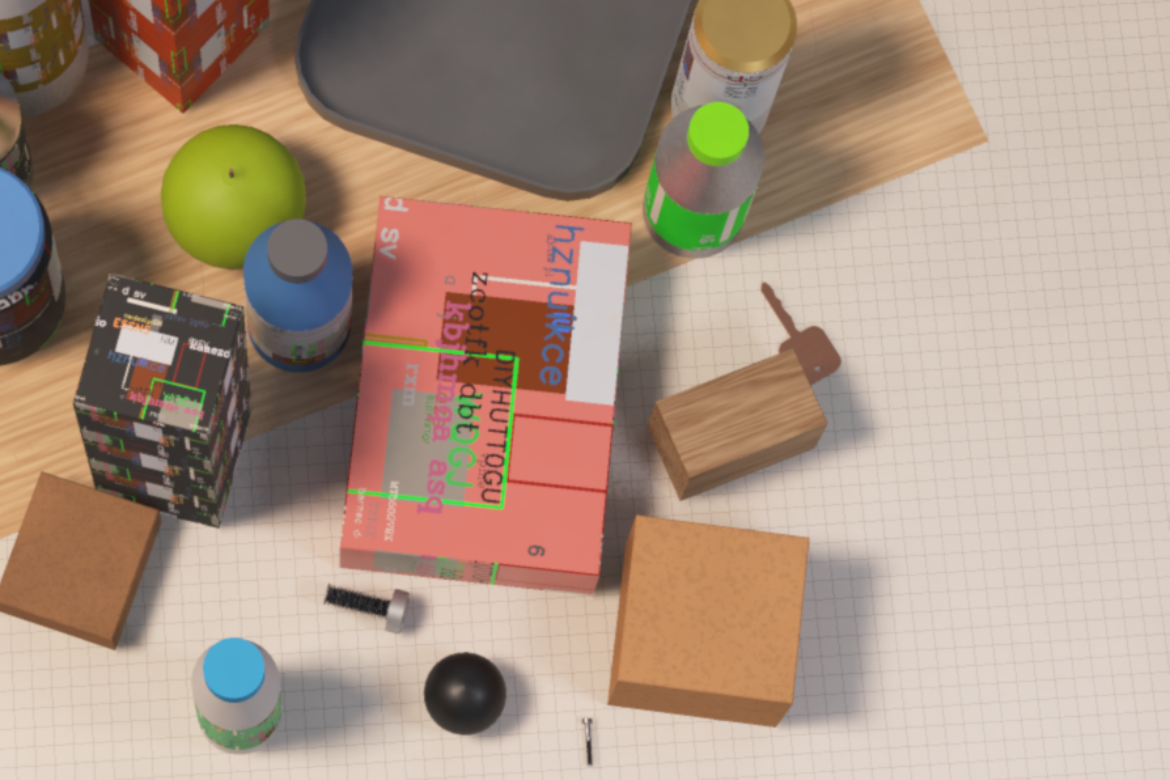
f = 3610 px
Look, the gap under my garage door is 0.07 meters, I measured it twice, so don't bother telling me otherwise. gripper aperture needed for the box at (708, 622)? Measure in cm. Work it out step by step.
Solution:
Depth ≈ 181.7 cm
Edges: (618, 609), (798, 633)
Span in the image = sqrt((798 - 618)^2 + (633 - 609)^2) = 182 px
True span = depth * span in the image / focal length = 181.7 * 182 / 3610 = 9.2 cm
